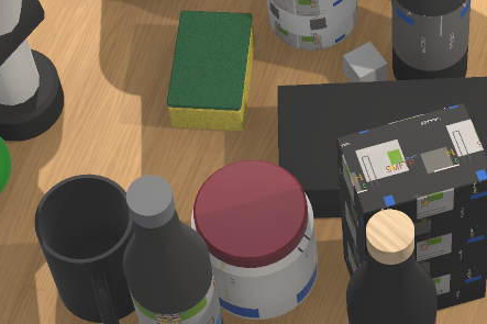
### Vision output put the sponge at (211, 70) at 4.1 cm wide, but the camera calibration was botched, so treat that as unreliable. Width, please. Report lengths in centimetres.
6.3 cm

